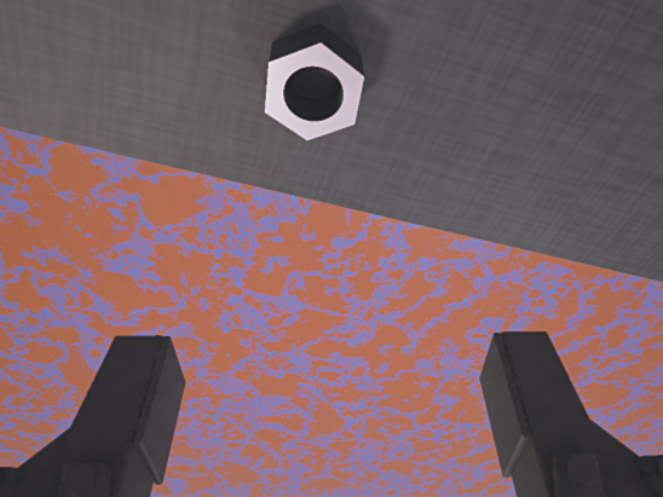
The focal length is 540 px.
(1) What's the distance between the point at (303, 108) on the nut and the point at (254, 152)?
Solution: Approximately 3.4 cm
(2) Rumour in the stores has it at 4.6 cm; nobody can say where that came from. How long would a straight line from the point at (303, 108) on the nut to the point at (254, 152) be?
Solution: Approximately 3.4 cm
